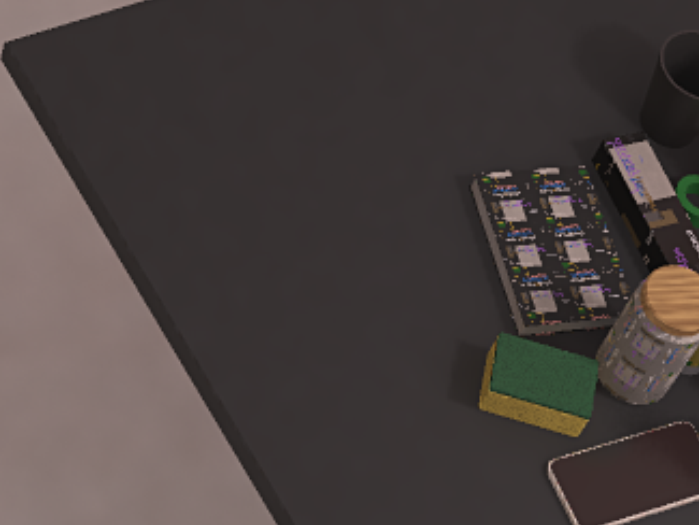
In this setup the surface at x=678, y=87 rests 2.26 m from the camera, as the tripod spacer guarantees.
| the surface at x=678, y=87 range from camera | 2.26 m |
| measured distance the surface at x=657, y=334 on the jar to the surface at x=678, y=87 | 0.28 m |
